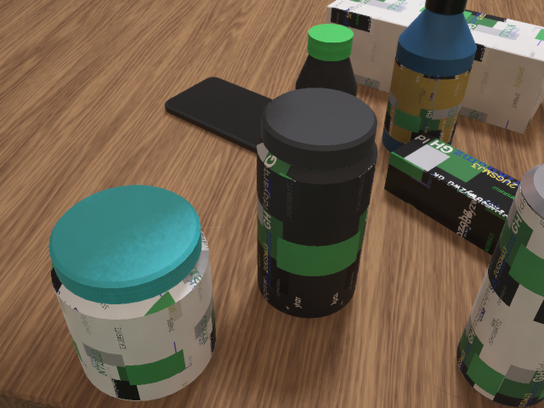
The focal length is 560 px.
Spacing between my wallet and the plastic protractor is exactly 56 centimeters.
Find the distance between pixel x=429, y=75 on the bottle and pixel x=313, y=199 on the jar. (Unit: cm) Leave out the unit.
20.1
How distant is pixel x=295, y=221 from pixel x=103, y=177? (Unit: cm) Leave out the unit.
22.4
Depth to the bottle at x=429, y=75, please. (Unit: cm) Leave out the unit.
43
